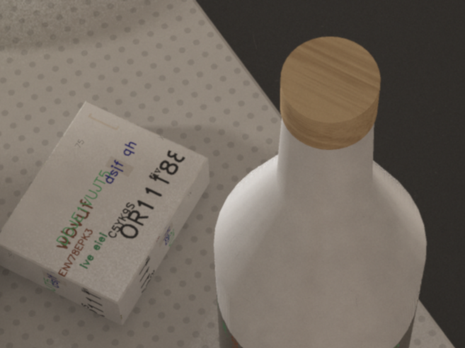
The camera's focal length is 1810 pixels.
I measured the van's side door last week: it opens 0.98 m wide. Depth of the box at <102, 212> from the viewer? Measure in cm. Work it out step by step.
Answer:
Real size: about 7.0 cm
Endpoints: (39, 172), (167, 250)
Size in the image = sqrt((167 - 39)^2 + (250 - 172)^2) = 150 px
Depth = focal length * real size / size in the image = 1810 * 7.0 / 150 = 84.5 cm
